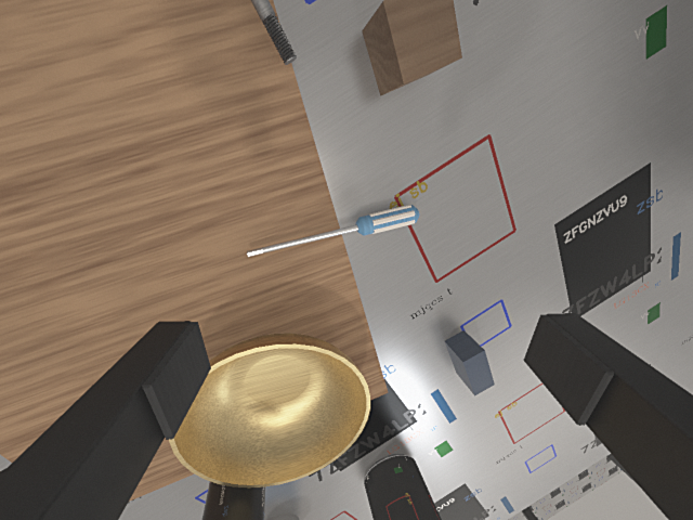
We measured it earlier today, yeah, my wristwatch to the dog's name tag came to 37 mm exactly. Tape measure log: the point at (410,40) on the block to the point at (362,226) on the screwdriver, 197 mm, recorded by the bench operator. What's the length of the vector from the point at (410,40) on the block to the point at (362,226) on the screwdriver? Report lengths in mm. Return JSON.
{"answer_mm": 197}

